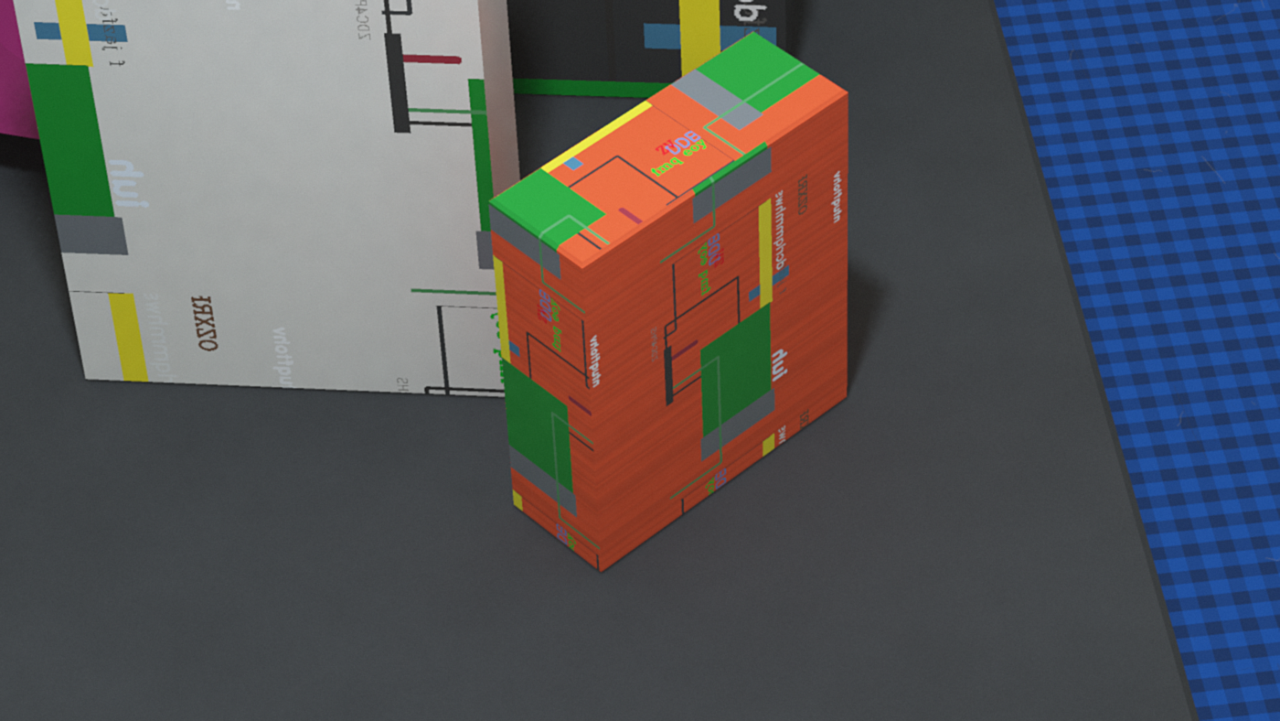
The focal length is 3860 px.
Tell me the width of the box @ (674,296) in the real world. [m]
0.088 m.
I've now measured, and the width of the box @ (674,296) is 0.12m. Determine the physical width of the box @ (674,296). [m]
0.12 m.
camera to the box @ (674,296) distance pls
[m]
1.077 m.
